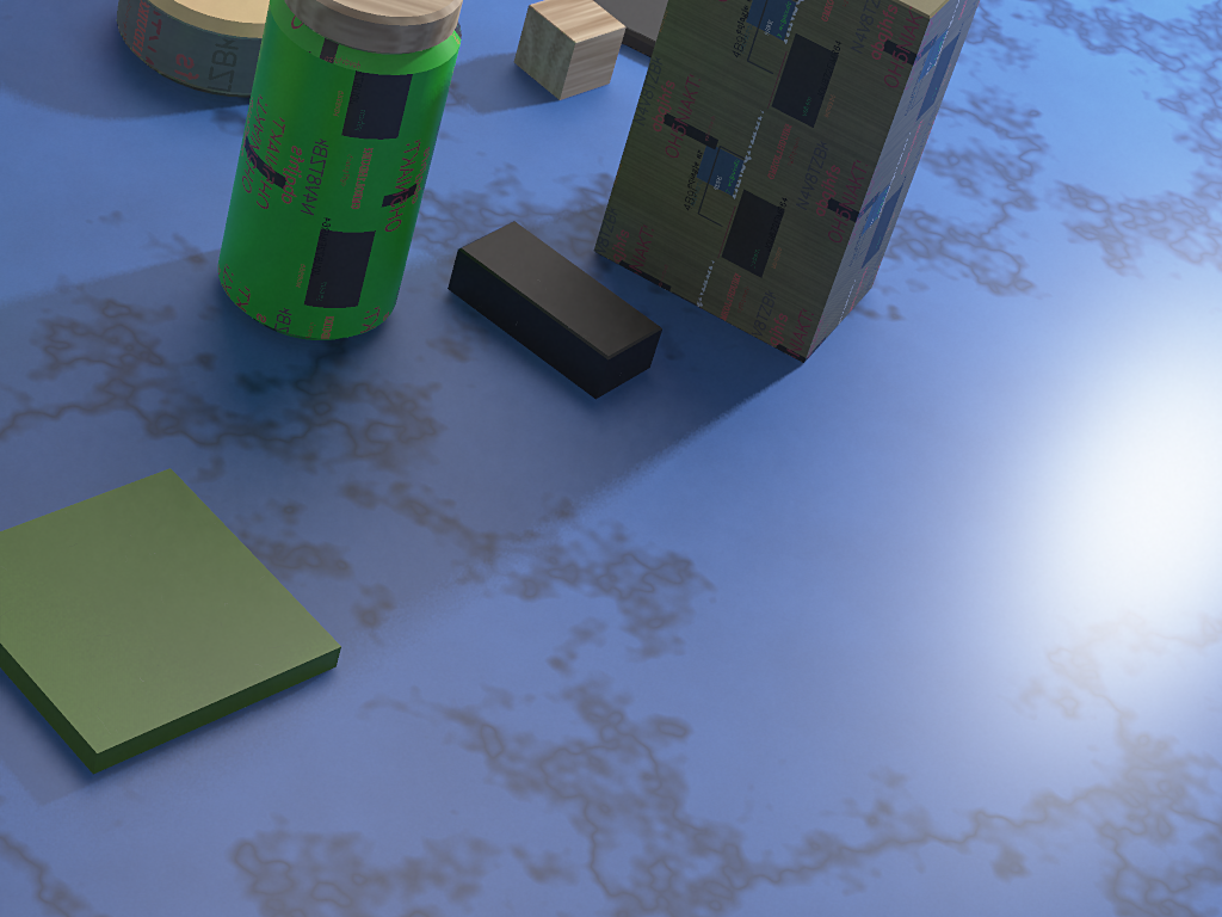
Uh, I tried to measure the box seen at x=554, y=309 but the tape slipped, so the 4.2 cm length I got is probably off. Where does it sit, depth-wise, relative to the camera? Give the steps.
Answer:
Physical size ≈ 7.9 cm
Opposite edges: (468, 244), (640, 372)
Size in pixels = √((640 - 468)² + (372 - 244)²) = 214 px
Focal length ≈ 2980 px
Depth = focal length × physical size / size in pixels = 2980 × 7.9 / 214 = 110.0 cm
